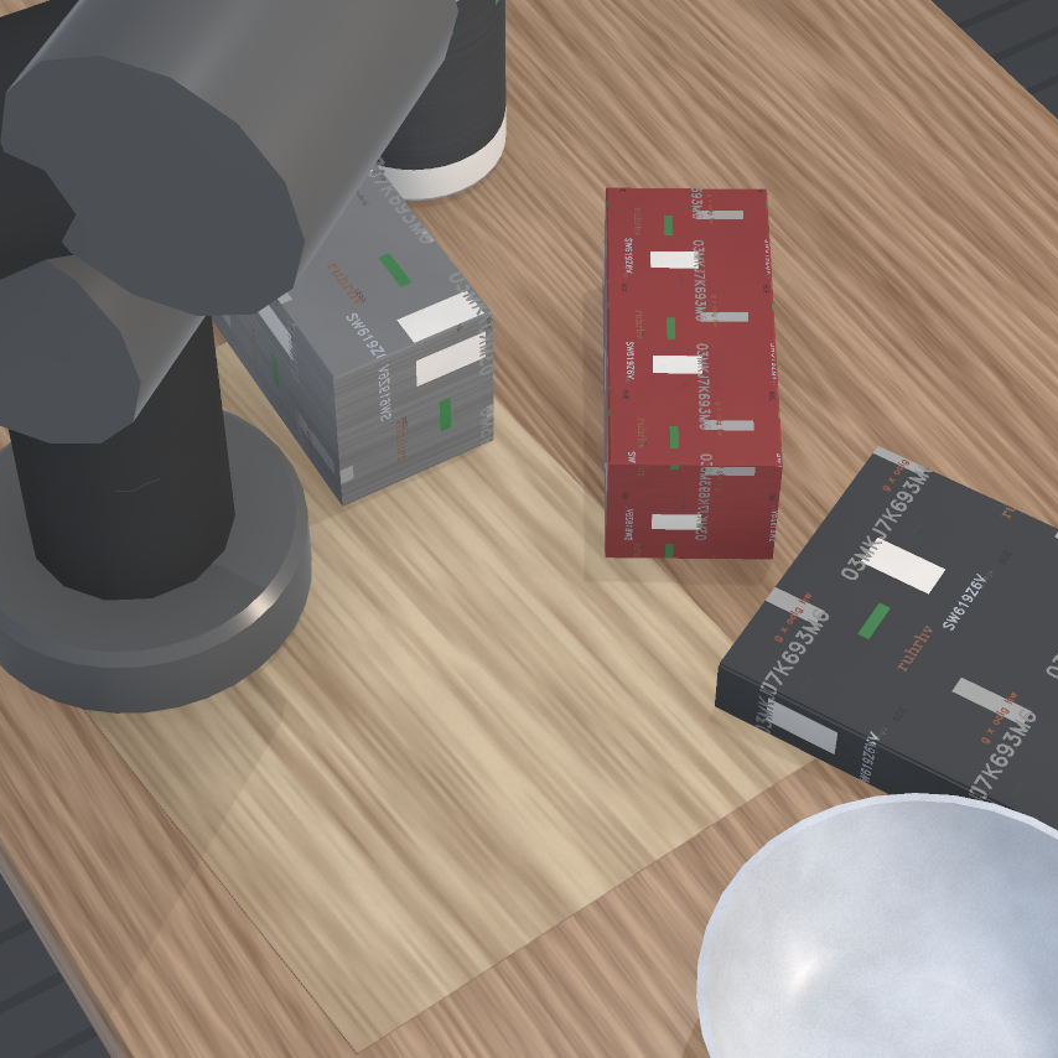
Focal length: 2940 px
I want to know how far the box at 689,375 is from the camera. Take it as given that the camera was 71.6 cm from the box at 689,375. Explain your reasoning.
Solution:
Distance: about 71.6 cm (your figure)
So the depth is 71.6 cm.
